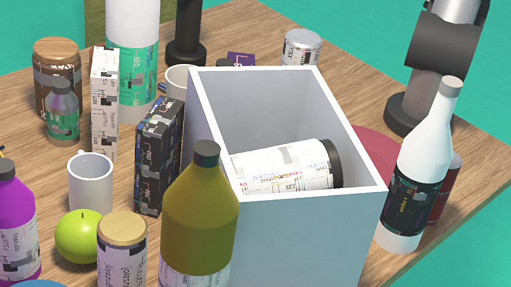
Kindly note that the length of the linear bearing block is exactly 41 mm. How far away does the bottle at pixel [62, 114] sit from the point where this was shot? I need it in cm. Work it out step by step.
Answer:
True size ≈ 5.2 cm
Edge pixels: (45, 113), (78, 112)
Apparent size = √((78 − 45)² + (113 − 112)²) = 33 px
Focal length ≈ 720 px
Distance = focal length × true size ÷ apparent size = 720 × 5.2 ÷ 33 = 113.5 cm
